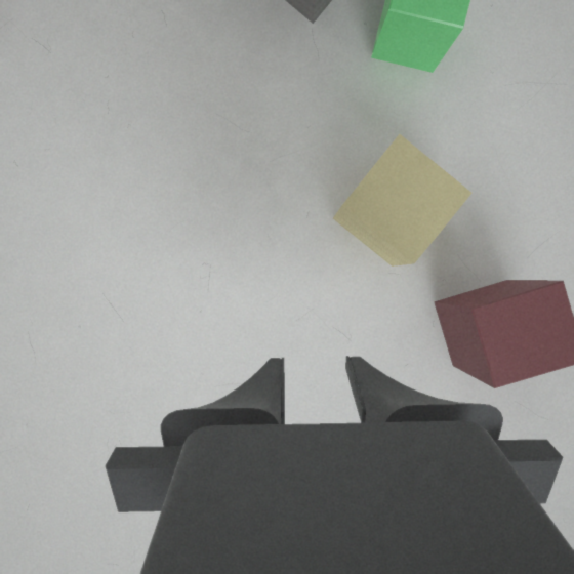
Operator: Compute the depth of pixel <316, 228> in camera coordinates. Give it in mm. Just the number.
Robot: 151
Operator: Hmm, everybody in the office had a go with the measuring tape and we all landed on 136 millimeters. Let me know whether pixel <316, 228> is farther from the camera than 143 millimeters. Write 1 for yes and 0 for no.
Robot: 0
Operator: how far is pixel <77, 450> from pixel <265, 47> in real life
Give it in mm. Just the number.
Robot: 177
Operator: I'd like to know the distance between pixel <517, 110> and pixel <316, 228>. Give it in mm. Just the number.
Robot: 90
